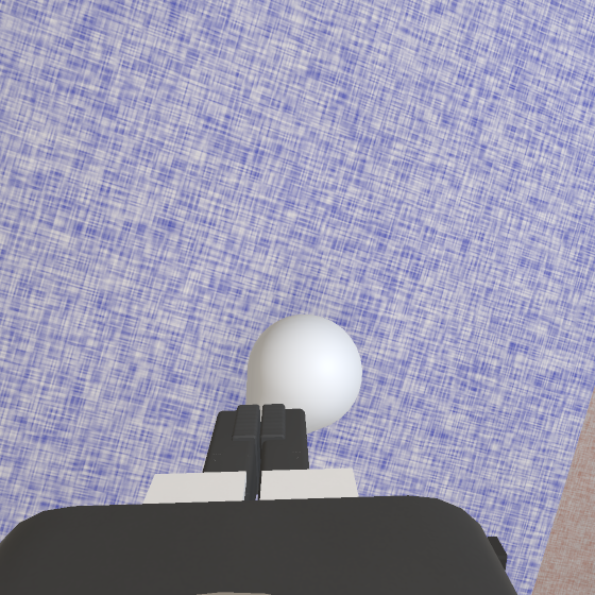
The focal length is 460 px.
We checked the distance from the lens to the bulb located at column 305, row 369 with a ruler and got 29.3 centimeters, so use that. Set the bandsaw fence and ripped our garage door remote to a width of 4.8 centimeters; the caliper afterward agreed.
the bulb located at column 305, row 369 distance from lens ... 29.3 centimeters.
